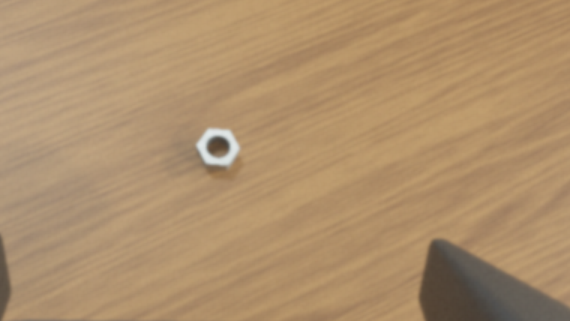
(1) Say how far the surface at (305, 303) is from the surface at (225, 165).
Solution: Approx. 4.1 cm.
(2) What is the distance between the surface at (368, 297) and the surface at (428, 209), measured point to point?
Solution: Approx. 3 cm.
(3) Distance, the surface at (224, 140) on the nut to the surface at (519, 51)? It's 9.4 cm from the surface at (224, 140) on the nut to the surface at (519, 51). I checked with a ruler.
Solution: 9.4 cm.
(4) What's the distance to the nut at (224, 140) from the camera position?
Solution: Approx. 17.4 cm.
